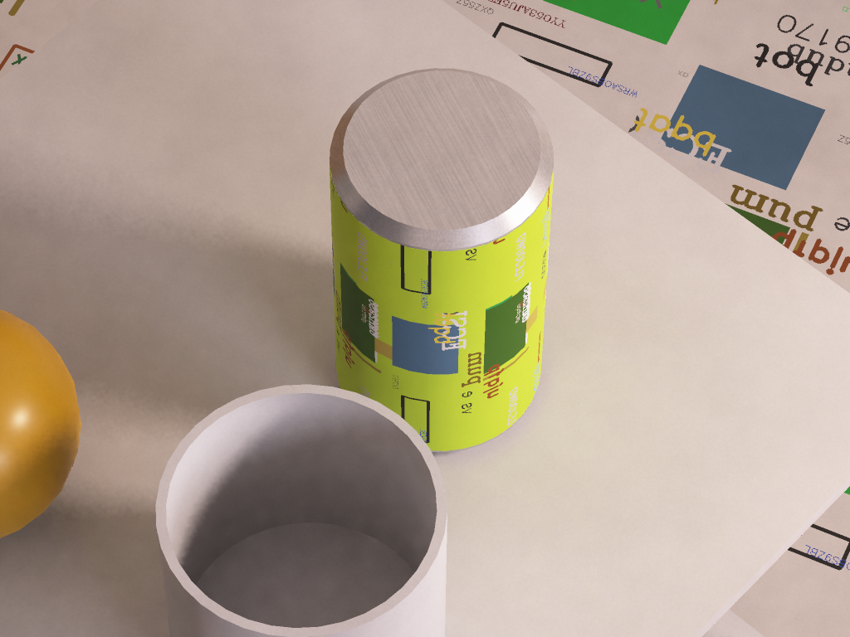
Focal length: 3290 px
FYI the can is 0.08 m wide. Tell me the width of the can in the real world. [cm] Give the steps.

Actual span ≈ 8.0 cm, as given
So the width is 8.0 cm.
